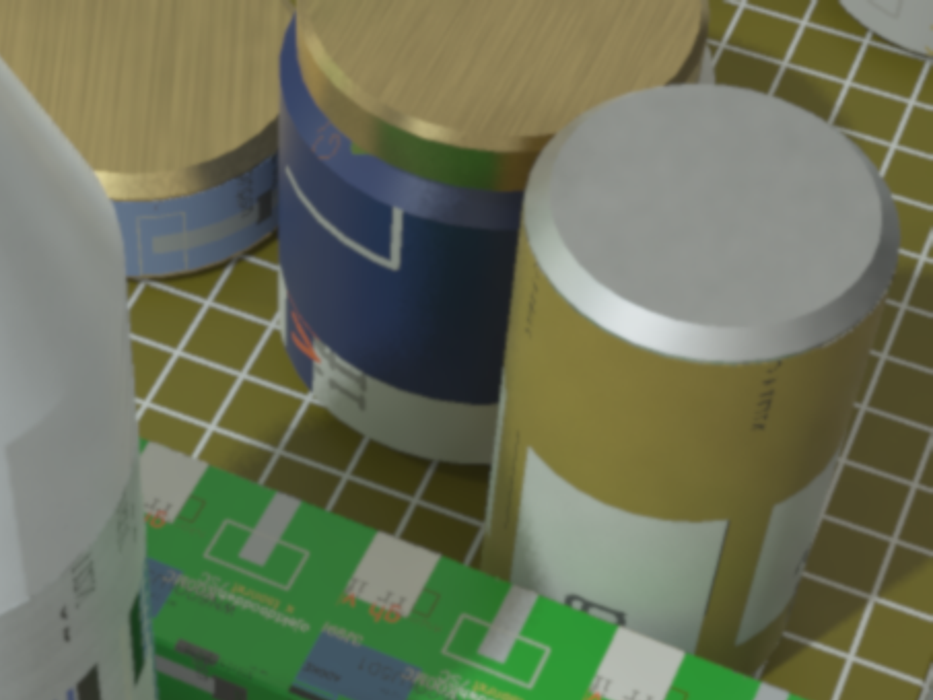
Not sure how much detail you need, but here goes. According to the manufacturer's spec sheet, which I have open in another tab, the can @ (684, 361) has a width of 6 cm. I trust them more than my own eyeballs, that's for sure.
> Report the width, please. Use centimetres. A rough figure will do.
6 cm
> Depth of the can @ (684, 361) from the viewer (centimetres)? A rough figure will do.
About 39 cm
